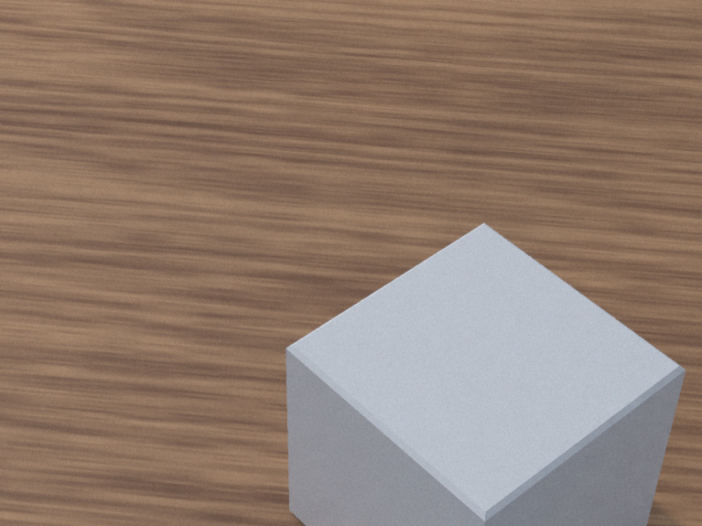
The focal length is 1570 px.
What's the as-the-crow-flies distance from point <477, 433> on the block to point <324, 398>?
30 mm
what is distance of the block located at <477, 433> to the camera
275 mm
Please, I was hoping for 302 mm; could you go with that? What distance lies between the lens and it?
275 mm
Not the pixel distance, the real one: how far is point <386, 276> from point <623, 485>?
97 mm
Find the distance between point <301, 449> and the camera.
306 mm
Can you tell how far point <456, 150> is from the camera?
409 mm
